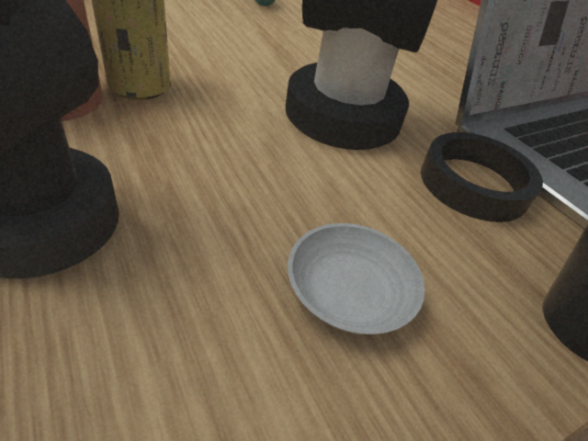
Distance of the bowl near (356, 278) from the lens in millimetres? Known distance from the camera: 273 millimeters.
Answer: According to the information above, 273 millimeters.
